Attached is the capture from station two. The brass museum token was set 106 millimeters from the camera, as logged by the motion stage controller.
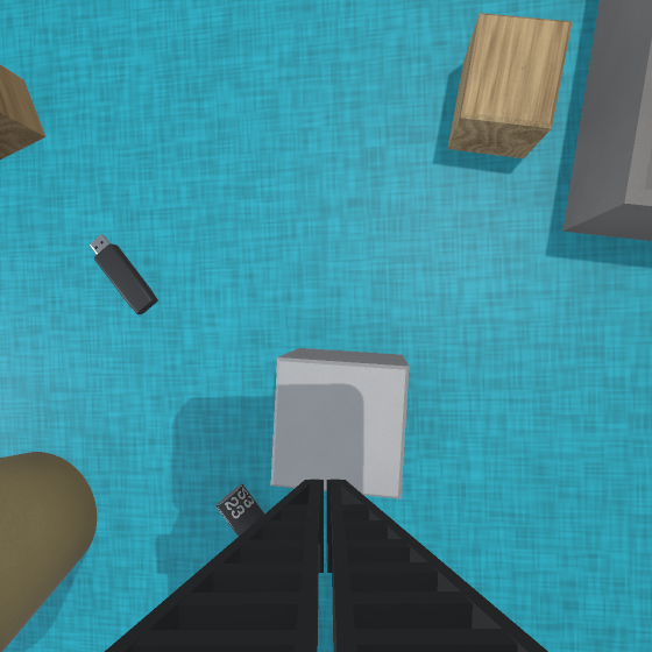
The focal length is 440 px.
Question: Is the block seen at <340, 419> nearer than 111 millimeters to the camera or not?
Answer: no

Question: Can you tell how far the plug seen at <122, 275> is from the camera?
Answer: 199 millimeters

